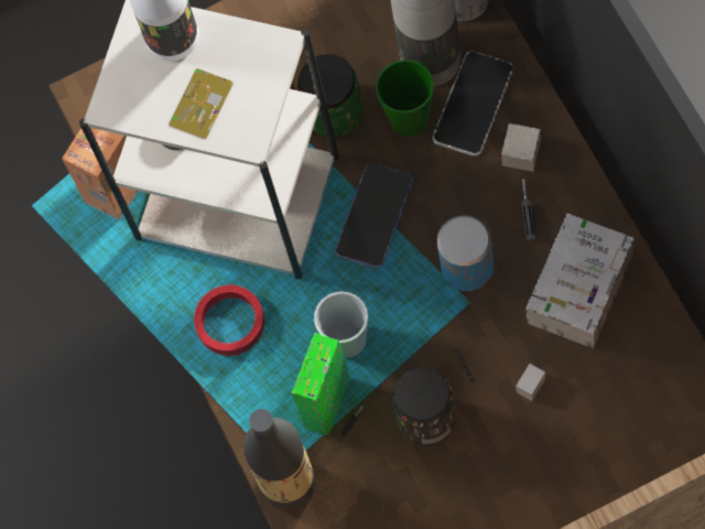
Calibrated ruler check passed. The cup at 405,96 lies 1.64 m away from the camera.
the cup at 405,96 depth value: 1.64 m
